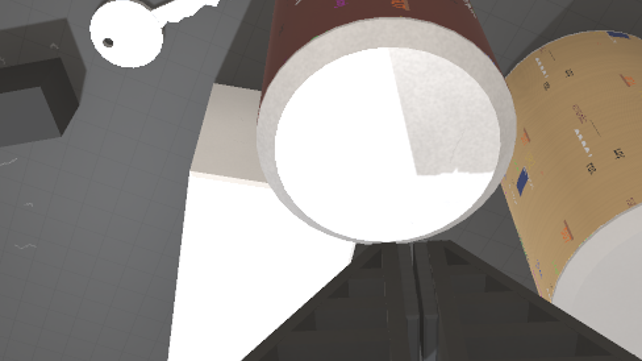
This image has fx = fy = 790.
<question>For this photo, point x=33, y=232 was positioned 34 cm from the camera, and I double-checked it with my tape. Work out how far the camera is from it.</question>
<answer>34 cm</answer>
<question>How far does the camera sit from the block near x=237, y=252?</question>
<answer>26.3 cm</answer>
